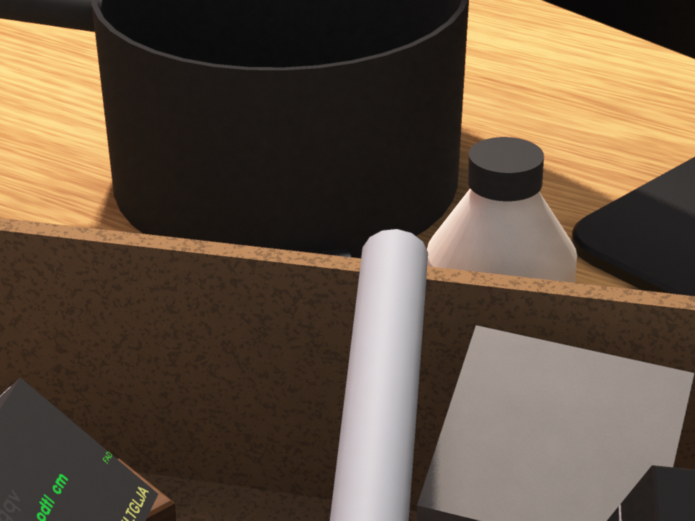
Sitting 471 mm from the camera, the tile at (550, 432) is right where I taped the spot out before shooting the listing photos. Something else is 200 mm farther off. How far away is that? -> 671 mm
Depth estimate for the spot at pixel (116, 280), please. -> 539 mm
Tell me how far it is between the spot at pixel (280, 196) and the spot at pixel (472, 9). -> 255 mm
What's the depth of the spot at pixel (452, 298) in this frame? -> 516 mm
